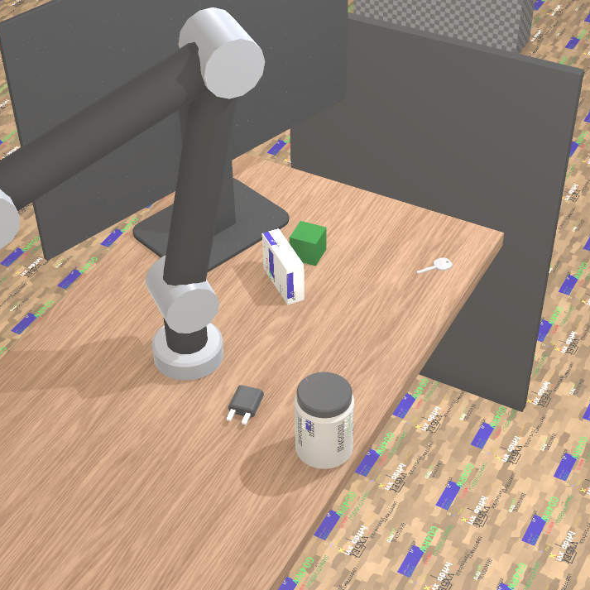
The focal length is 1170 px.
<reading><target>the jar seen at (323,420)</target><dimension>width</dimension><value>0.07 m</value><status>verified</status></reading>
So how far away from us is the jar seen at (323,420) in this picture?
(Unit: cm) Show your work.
True size = 7.0 cm (from the question)
Edges: (295, 420), (352, 420)
Apparent size = 352 − 295 = 57 px
Distance = focal length × true size / apparent size = 1170 × 7.0 / 57 = 143.7 cm
